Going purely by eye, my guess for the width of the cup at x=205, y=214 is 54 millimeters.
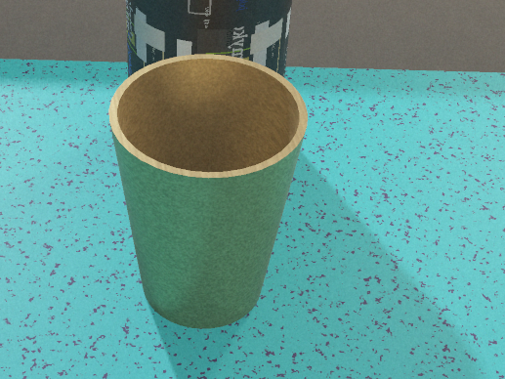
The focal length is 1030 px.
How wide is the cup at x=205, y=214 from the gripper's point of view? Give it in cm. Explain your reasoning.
Distance: about 38.4 cm
Opposite edges: (118, 166), (283, 211)
Apparent size = sqrt((283 - 118)^2 + (211 - 166)^2) = 171 px
Physical size = distance * apparent size / focal length = 38.4 * 171 / 1030 = 6.4 cm
